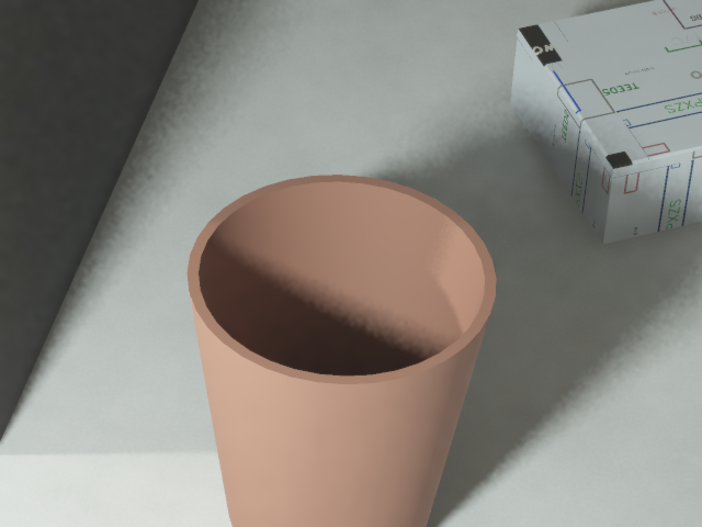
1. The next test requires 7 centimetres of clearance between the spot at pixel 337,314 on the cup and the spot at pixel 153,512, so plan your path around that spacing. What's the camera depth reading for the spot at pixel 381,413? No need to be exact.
Roughly 76 centimetres.
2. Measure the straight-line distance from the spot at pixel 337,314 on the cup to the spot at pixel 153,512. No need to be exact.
Roughly 8 centimetres.
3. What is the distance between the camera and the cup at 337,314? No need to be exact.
Roughly 83 centimetres.
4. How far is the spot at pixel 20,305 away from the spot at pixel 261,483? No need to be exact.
Roughly 10 centimetres.
